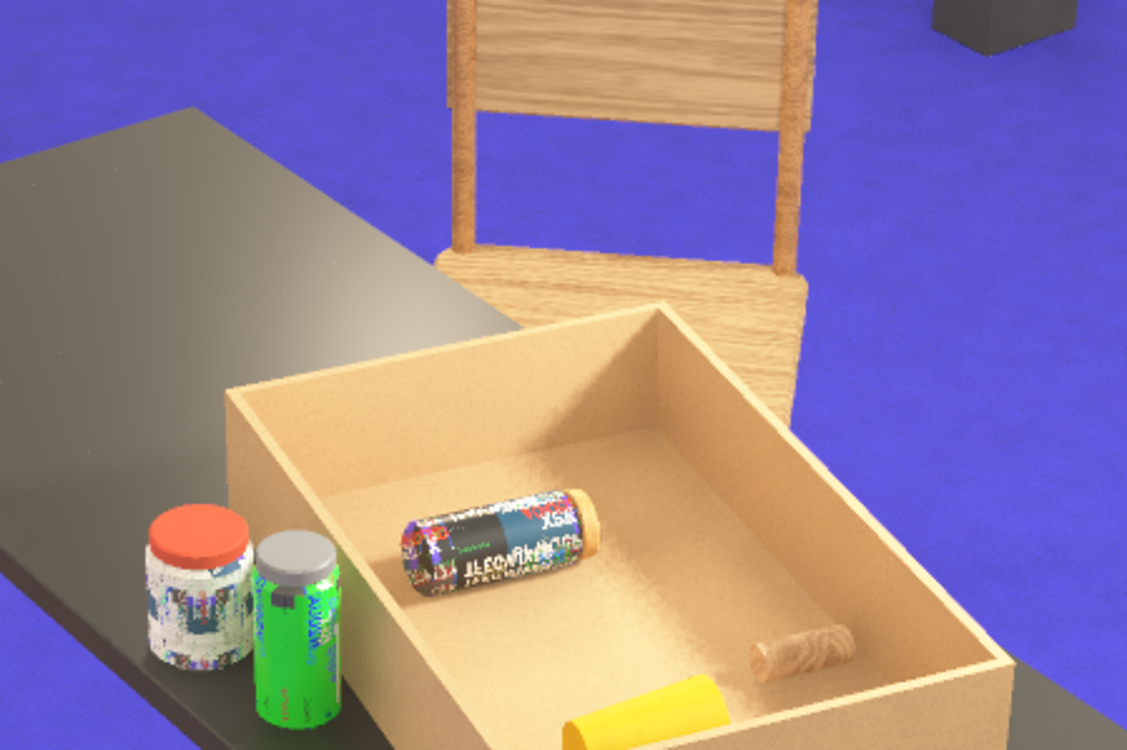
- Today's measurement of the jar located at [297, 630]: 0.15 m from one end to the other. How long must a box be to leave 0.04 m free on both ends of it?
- 0.23 m
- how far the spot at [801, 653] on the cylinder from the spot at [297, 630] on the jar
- roughly 0.39 m
